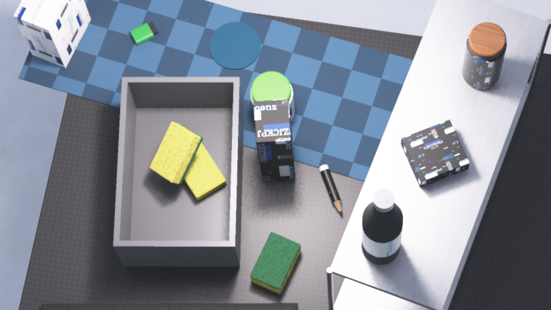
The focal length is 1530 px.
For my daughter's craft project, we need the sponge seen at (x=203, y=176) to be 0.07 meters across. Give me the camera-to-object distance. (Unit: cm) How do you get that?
Actual size ≈ 6.1 cm
Endpoints: (186, 182), (215, 163)
Size in pixels = √((215 - 186)² + (182 - 163)²) = 35 px
Depth = focal length × actual size / size in pixels = 1530 × 6.1 / 35 = 266.7 cm
